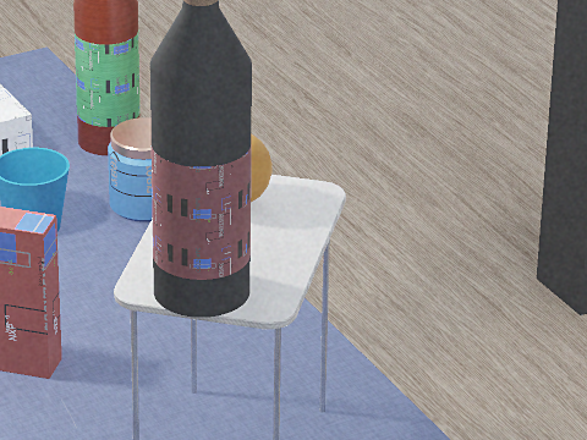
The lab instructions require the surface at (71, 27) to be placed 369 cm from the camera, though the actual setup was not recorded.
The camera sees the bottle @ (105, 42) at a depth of 291 cm.
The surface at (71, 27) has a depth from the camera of 470 cm.
